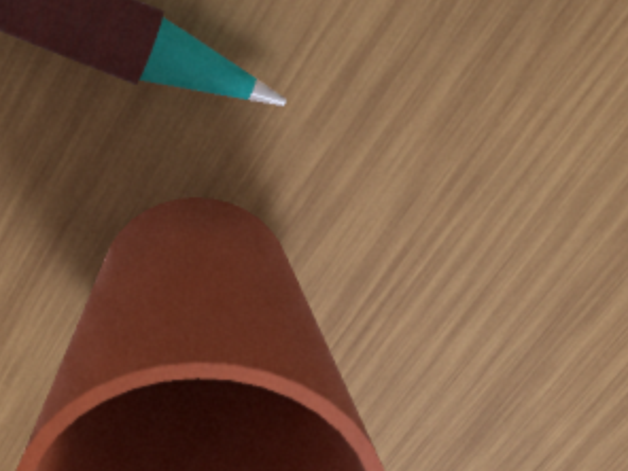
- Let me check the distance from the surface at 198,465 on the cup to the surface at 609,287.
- 11.6 cm
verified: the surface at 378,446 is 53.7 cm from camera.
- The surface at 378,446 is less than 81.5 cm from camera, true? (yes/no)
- Yes
